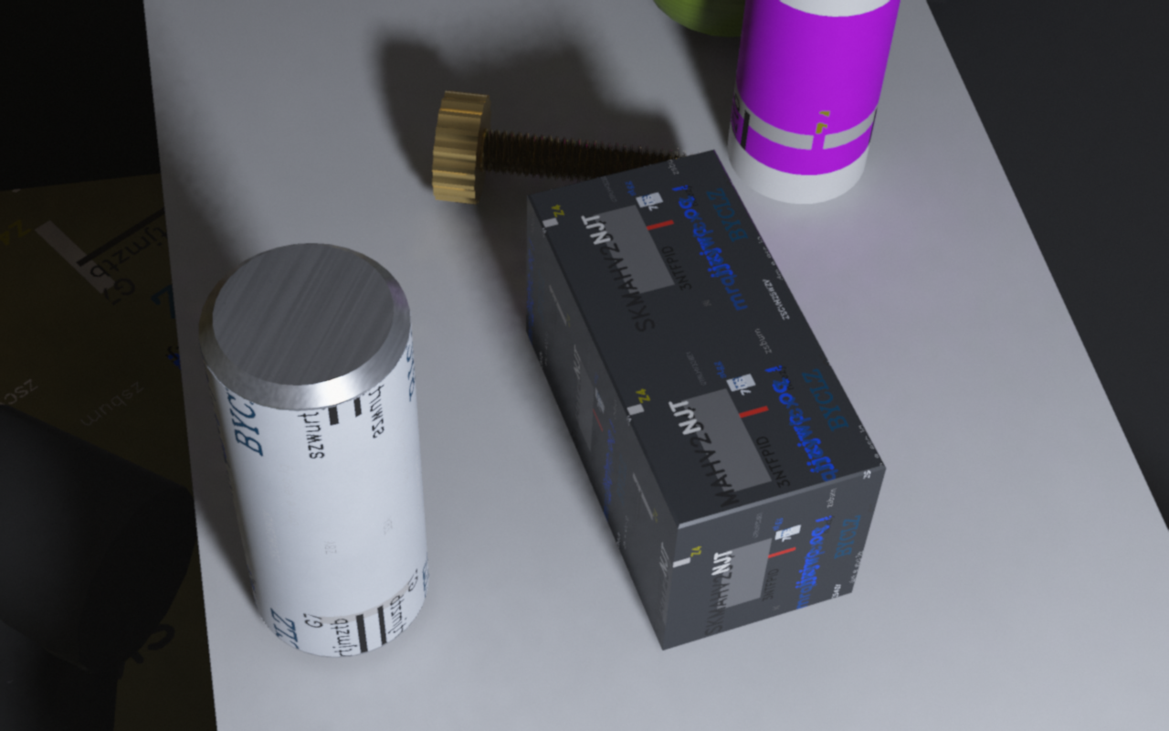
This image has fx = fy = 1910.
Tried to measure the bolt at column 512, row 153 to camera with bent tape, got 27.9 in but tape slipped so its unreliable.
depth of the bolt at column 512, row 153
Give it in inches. ~26.1 in
